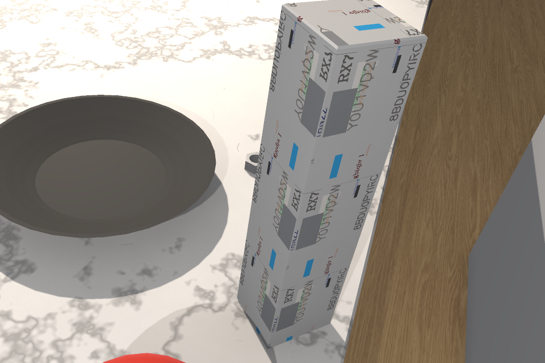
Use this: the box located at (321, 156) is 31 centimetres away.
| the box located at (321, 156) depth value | 31 centimetres |
